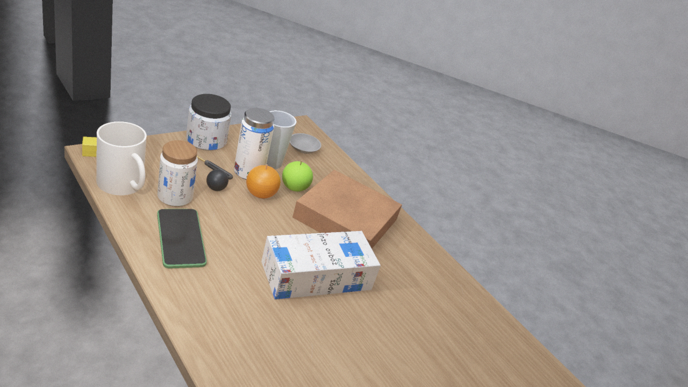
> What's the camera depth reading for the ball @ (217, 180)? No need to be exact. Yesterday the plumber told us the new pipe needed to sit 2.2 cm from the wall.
It's 117 cm away.
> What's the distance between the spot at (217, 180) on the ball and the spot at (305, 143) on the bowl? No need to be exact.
Approximately 30 cm.
